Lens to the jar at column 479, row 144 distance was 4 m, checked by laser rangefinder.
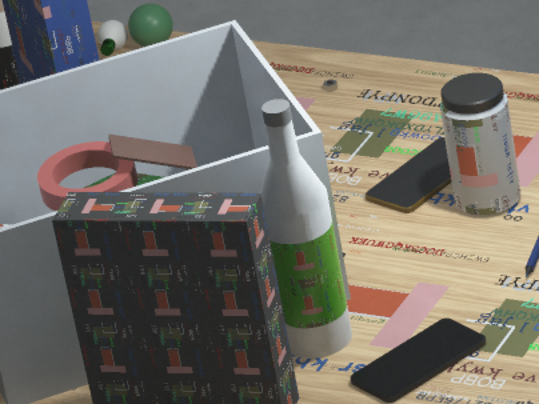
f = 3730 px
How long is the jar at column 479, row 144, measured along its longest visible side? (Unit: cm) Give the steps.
Depth ≈ 400.0 cm (from the question)
Edge pixels: (469, 73), (490, 215)
Span in the image = √((490 − 469)² + (215 − 73)²) = 144 px
Physical span = depth × span in the image ÷ focal length = 400.0 × 144 ÷ 3730 = 15.4 cm
